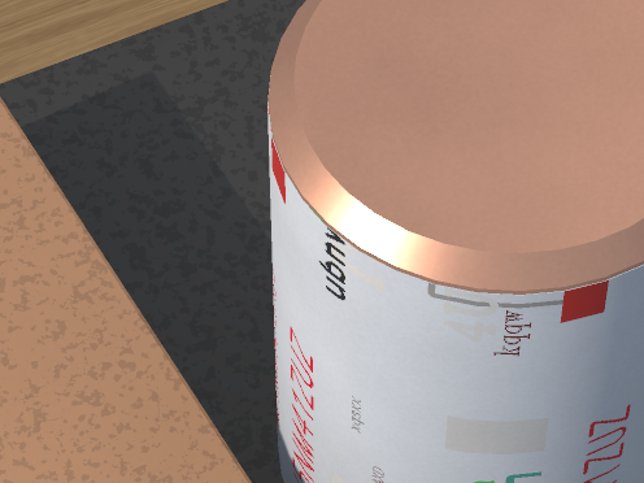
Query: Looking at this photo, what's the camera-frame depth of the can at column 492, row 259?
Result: ~0.392 meters.
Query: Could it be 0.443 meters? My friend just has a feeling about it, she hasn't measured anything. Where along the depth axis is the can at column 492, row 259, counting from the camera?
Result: ~0.392 meters.
